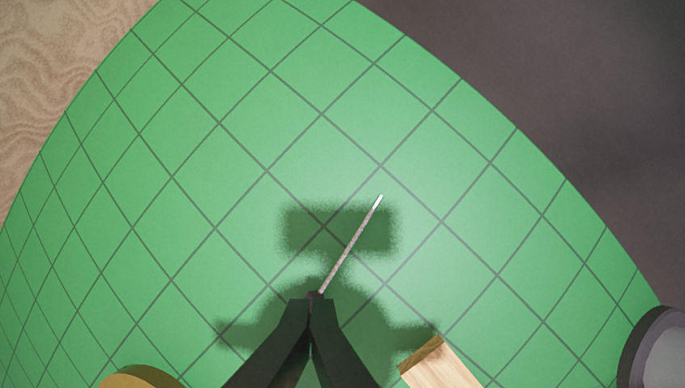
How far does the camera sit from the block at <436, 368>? 16.8 centimetres
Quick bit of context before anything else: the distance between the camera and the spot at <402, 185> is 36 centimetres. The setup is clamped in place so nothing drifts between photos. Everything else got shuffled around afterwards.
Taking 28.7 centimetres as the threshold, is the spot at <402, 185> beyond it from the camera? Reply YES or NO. YES
